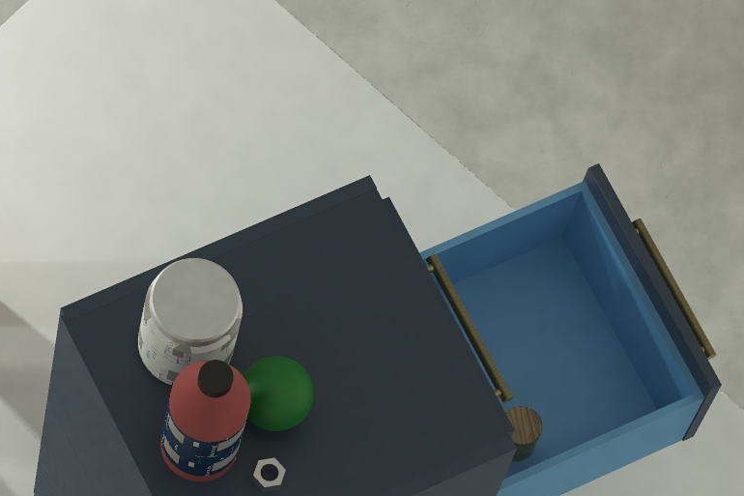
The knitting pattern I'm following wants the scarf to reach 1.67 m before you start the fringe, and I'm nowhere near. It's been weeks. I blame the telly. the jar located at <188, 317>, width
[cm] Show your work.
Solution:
Distance from the camera ≈ 399.9 cm
Endpoints: (143, 313), (238, 332)
Size in the image = √((238 − 143)² + (332 − 313)²) = 97 px
Focal length ≈ 4560 px
Physical size = distance from the camera × size in the image ÷ focal length = 399.9 × 97 ÷ 4560 = 8.5 cm
